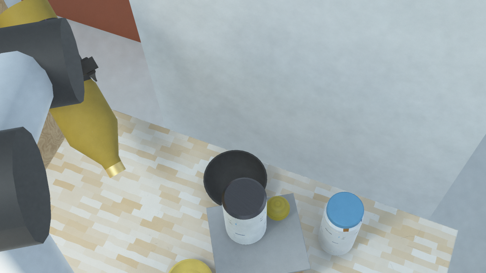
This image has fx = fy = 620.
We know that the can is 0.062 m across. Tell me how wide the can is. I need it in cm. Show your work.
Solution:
Physical size = 6.2 cm (your figure)
No estimate is needed, so the answer is 6.2 cm.
